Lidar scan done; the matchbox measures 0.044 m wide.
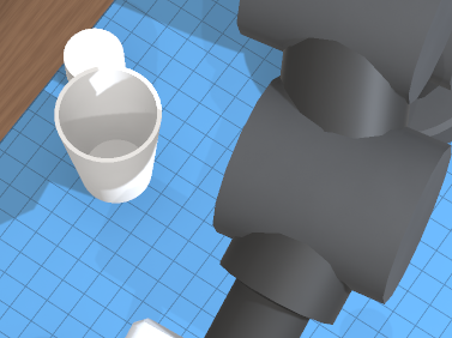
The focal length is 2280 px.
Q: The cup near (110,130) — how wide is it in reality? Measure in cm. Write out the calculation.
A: Distance from the camera ≈ 149.6 cm
Edge pixels: (70, 154), (161, 108)
Size in pixels = sqrt((161 - 70)^2 + (154 - 108)^2) = 102 px
True size = distance from the camera * size in pixels / focal length = 149.6 * 102 / 2280 = 6.7 cm
